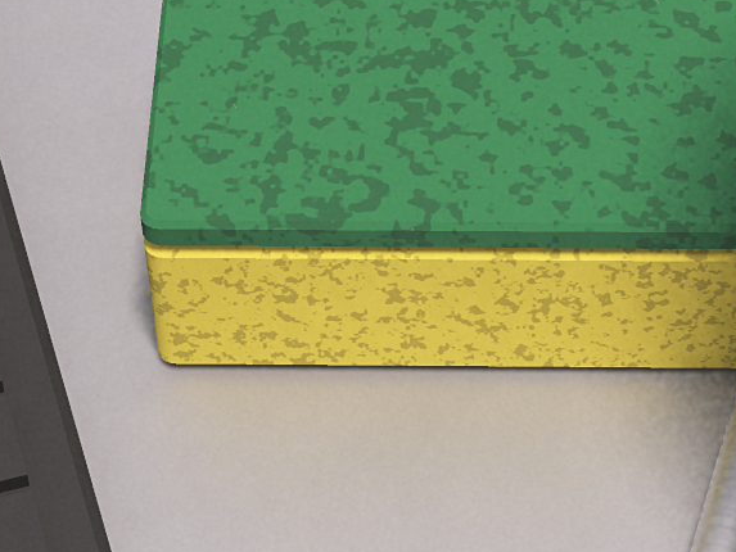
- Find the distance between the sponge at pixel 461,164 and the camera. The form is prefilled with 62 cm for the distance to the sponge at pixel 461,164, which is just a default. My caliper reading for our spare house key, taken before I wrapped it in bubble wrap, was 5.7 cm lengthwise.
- About 50.8 cm.
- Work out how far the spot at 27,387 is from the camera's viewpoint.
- About 51.3 cm.
